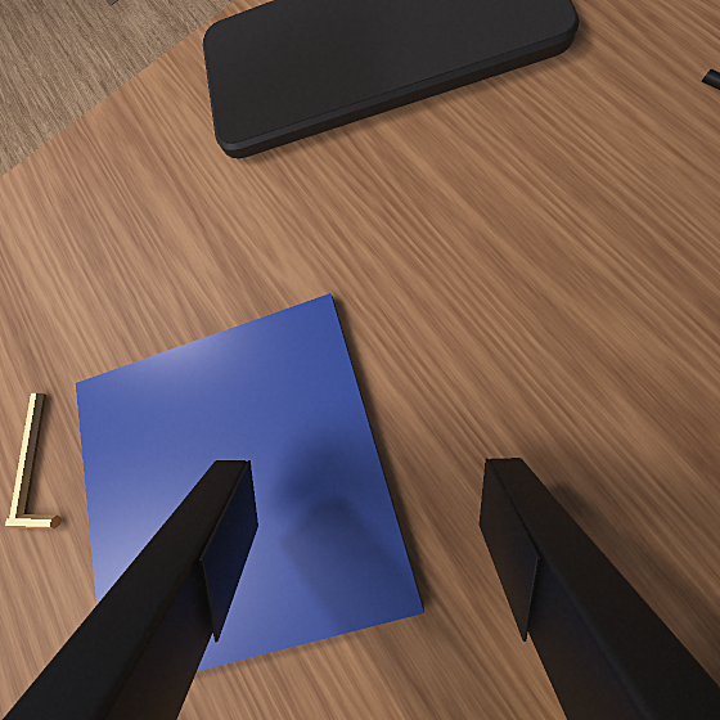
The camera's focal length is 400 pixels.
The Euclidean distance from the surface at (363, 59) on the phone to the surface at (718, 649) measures 9 inches.
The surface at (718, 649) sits 4 inches from the camera.
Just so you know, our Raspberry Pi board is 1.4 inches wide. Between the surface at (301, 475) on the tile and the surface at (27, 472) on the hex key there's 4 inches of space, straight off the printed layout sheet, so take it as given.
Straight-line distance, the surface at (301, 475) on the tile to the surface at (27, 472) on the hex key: 4 inches.
